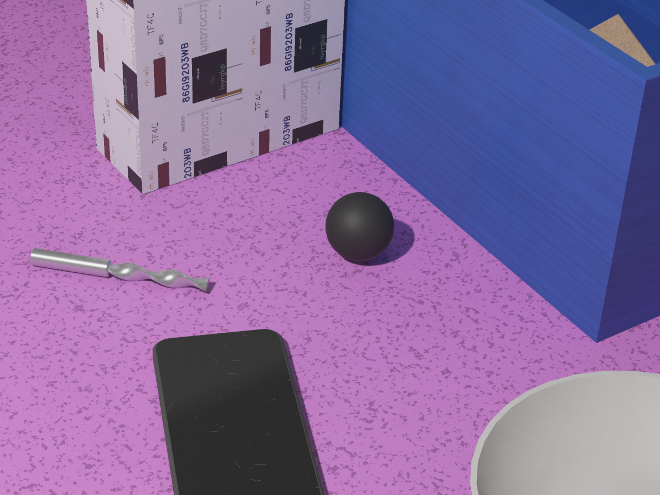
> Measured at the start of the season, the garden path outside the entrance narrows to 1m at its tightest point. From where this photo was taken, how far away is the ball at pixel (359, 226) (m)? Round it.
0.86m.
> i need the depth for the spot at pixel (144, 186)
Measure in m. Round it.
The spot at pixel (144, 186) sits about 0.93m away.
